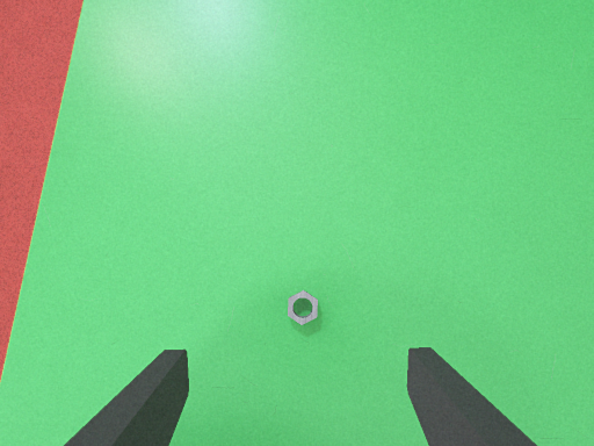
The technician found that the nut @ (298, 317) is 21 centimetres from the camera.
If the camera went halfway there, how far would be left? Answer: 10.5 centimetres
